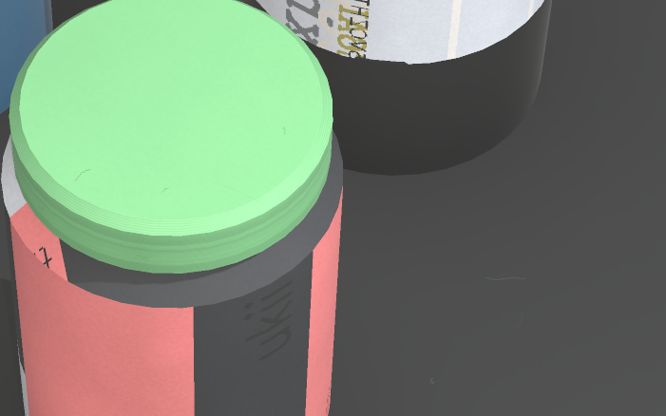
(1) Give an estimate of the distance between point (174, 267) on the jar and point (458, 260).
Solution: 150 millimetres
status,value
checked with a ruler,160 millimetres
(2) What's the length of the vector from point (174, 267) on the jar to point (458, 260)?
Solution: 160 millimetres
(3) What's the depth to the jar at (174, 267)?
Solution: 496 millimetres
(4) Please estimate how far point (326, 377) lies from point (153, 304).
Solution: 72 millimetres
